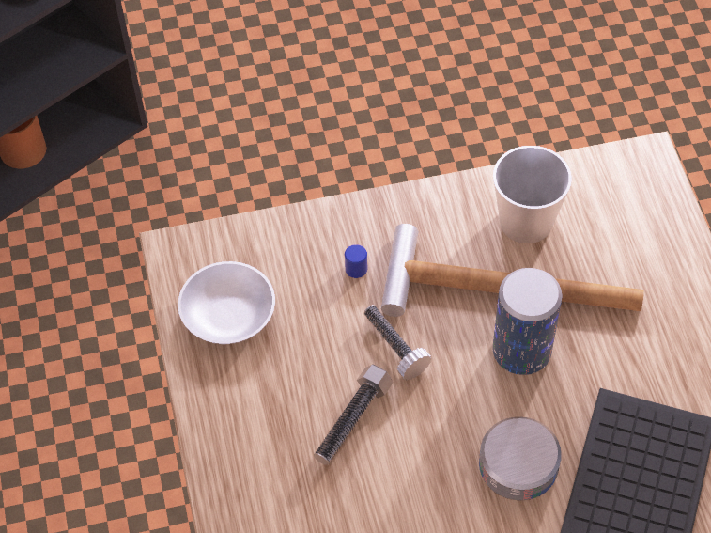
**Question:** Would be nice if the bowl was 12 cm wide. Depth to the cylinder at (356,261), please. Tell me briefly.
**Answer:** Looks like 171 cm.

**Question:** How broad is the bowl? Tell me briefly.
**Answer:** About 11 cm.

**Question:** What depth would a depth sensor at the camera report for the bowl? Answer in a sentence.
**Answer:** It's 171 cm away.

